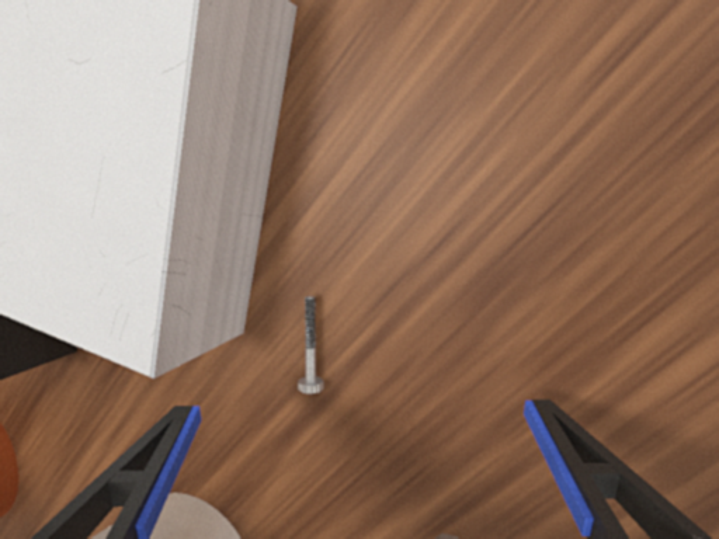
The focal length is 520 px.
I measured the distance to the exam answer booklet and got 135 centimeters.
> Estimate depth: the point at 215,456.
17 centimeters
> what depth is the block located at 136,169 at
11 centimeters
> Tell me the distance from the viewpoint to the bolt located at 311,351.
14 centimeters
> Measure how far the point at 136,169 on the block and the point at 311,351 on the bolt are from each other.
6 centimeters
